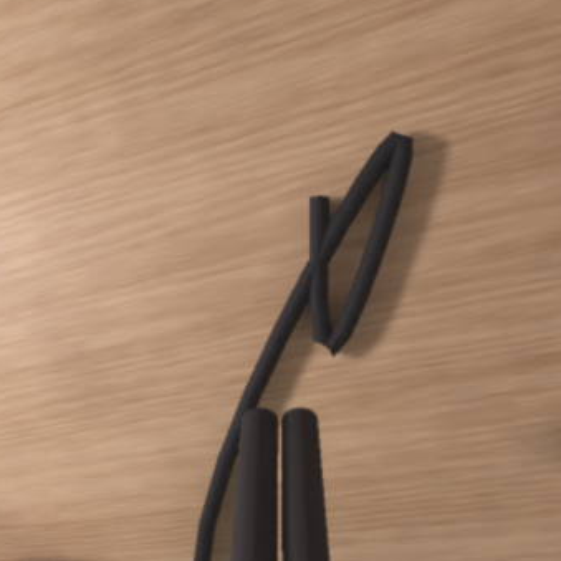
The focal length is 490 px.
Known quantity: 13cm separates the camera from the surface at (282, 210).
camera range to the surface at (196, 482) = 13.7cm.
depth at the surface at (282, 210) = 13cm.
